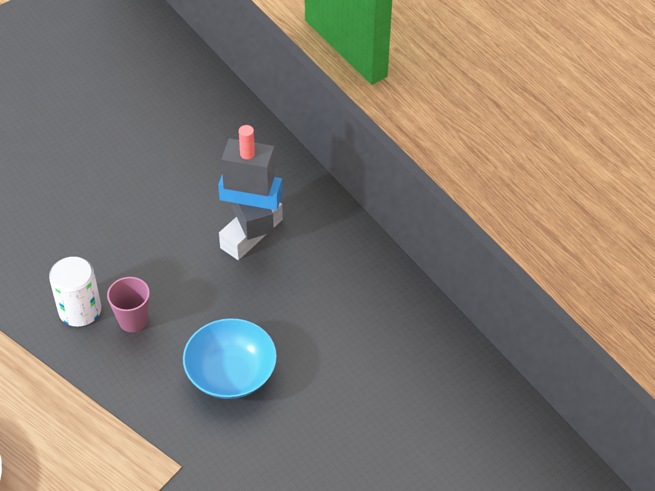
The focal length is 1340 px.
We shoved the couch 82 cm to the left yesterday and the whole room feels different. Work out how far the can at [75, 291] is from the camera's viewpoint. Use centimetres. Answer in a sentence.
I'd estimate 222 cm.
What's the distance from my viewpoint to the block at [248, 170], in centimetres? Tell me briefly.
Looks like 226 cm.
